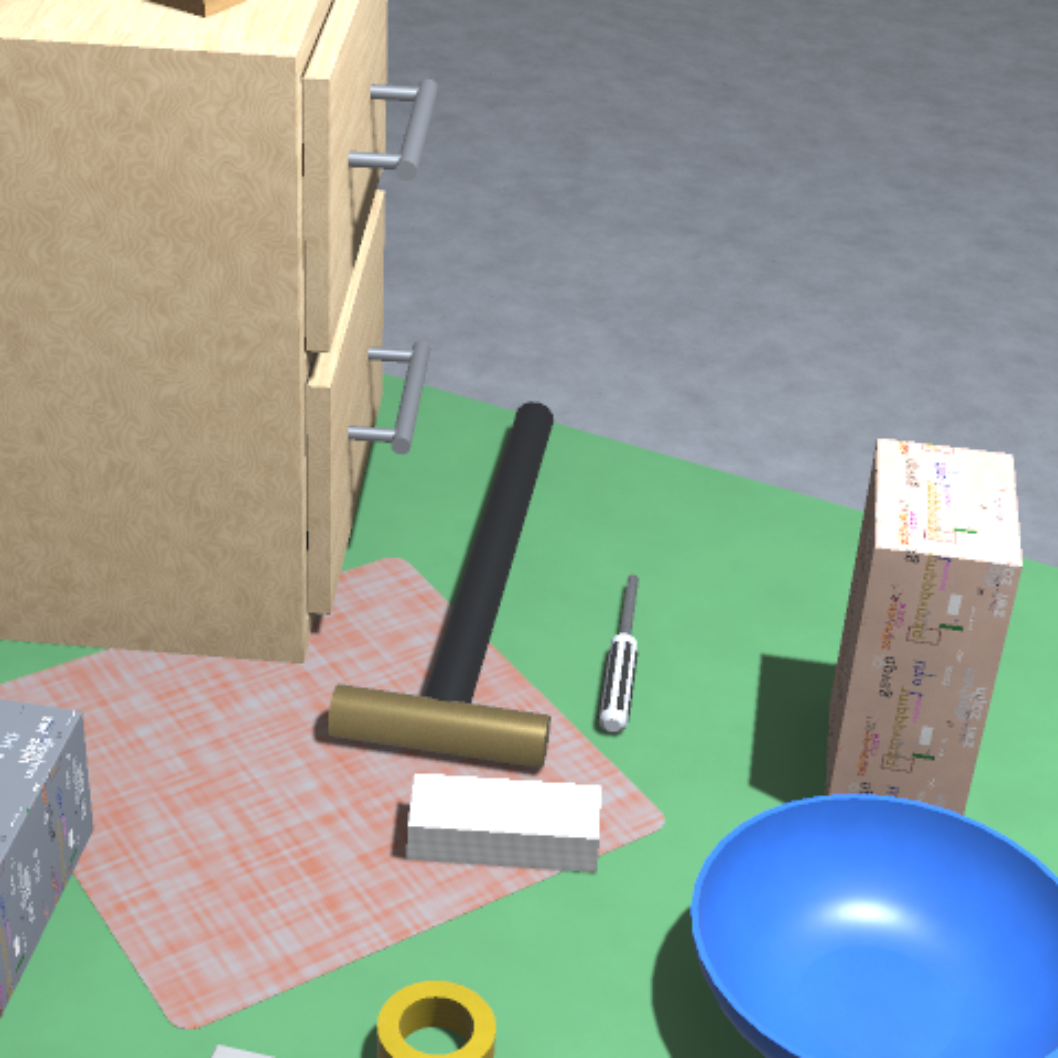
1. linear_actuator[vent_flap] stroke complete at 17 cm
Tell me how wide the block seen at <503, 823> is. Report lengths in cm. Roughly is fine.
4 cm wide.
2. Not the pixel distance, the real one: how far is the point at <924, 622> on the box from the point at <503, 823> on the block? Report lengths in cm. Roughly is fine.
Close to 22 cm.
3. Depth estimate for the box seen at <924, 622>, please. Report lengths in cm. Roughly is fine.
Its depth is about 91 cm.
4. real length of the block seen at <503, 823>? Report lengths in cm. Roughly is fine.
9 cm end to end.
